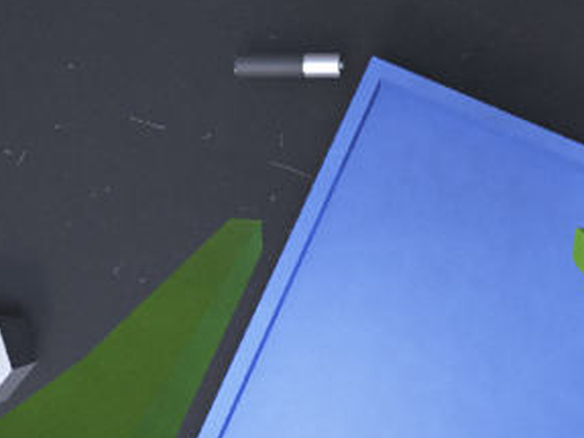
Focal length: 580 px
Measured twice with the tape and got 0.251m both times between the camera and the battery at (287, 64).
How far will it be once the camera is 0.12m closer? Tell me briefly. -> That would be 0.131m.
